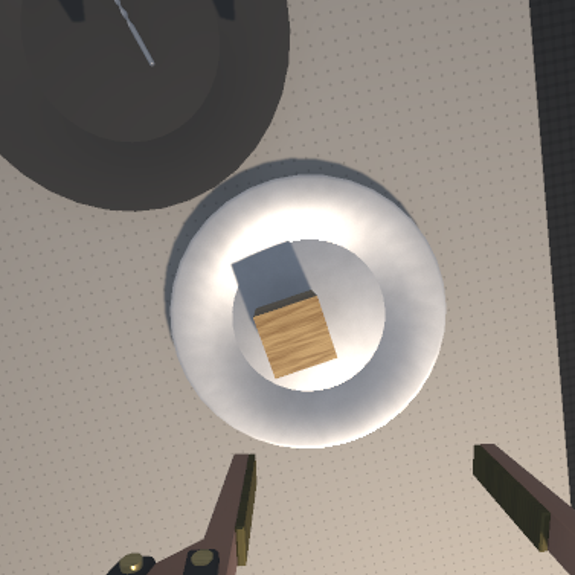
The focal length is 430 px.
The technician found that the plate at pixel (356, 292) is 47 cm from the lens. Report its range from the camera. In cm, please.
47
